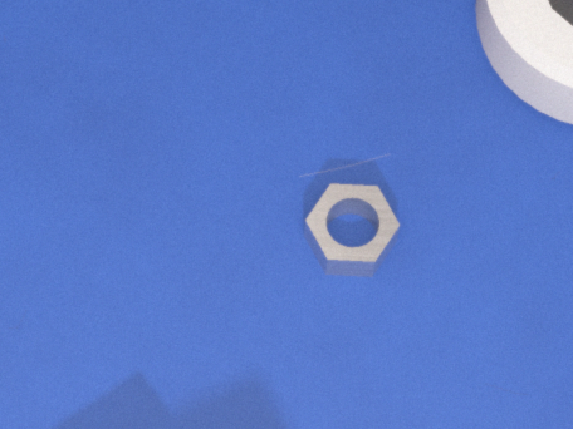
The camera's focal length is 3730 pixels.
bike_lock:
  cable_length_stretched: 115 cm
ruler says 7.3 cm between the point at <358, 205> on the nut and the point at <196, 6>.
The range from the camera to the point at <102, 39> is 98.8 cm.
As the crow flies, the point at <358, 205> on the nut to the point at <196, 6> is 7.3 cm.
